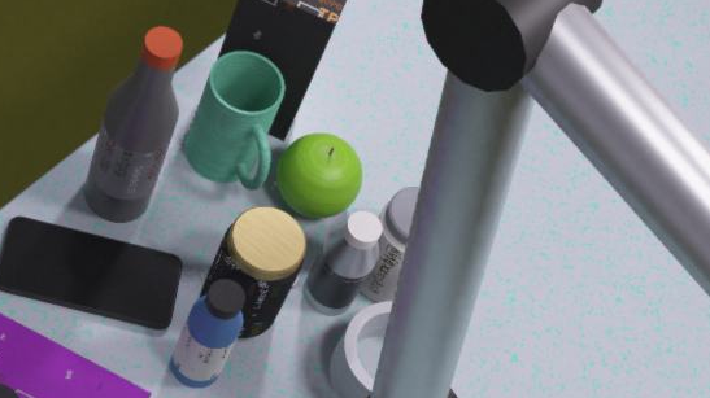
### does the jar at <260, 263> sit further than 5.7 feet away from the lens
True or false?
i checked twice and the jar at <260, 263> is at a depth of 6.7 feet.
true

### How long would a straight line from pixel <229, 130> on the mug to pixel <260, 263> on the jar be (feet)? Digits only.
0.7

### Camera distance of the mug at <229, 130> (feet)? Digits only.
7.1

